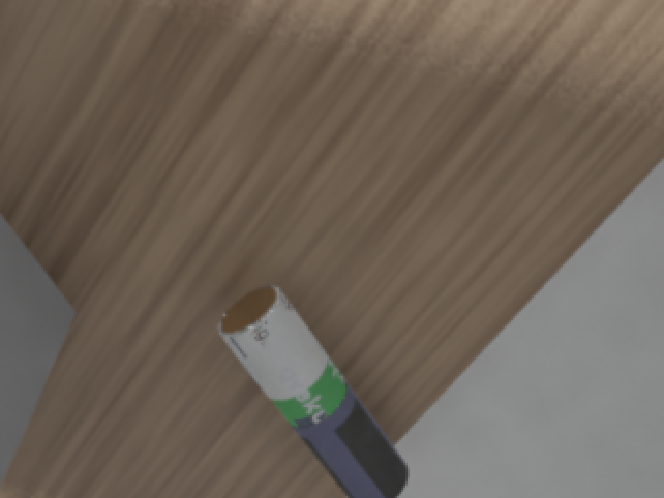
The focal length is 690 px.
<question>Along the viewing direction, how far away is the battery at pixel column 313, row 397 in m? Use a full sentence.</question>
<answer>The scene depth at the battery at pixel column 313, row 397 is 0.131m.</answer>
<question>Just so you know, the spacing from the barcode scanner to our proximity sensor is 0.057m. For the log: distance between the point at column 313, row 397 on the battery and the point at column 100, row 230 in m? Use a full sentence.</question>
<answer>Taking depth into account, the point at column 313, row 397 on the battery and the point at column 100, row 230 are 0.052m apart.</answer>
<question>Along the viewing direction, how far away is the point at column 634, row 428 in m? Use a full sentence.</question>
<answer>The camera sees the point at column 634, row 428 at a depth of 0.165m.</answer>
